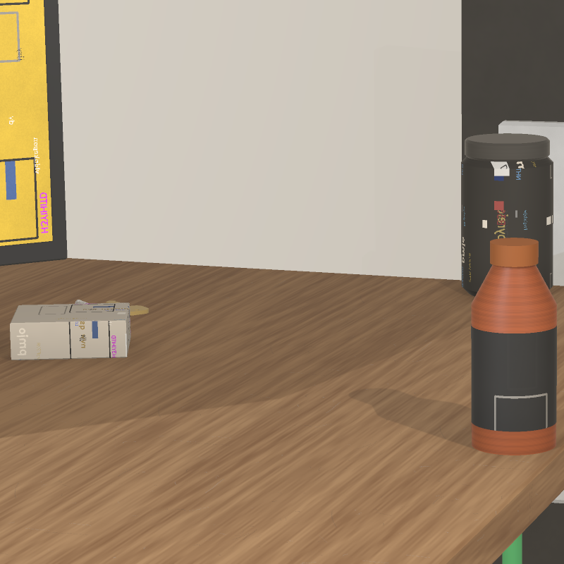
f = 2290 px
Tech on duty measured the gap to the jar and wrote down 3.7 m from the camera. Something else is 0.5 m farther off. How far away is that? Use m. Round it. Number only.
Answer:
4.2
